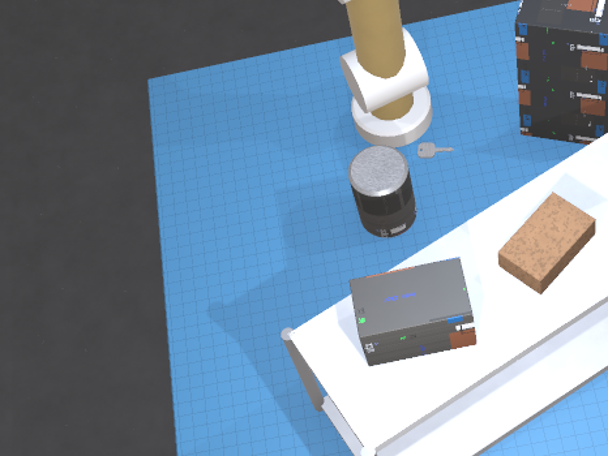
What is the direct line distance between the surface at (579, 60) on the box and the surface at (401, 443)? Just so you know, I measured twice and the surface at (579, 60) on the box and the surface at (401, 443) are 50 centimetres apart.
50 centimetres.

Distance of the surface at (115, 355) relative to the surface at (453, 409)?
106 centimetres.

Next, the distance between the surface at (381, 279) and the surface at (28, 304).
135 centimetres.

